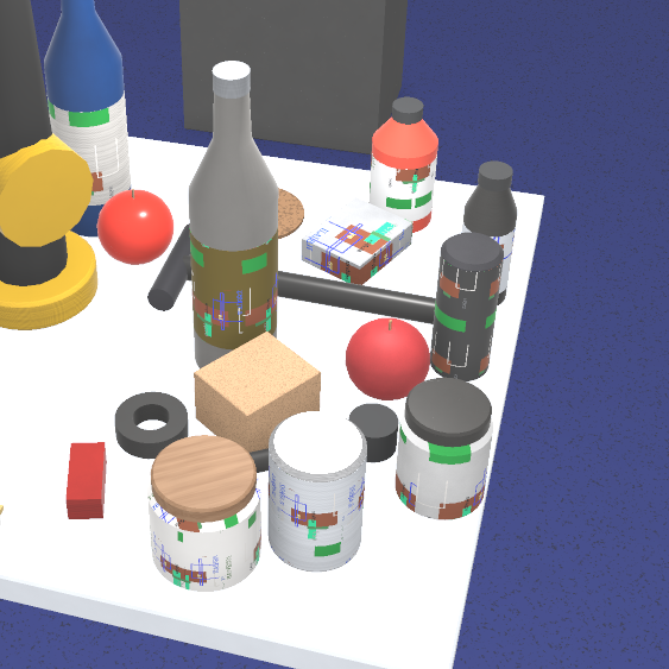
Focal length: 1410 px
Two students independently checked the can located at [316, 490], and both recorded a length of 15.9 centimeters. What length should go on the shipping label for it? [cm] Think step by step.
Actual span ≈ 15.9 cm, as given
There's nothing to calculate: the length is 15.9 cm.
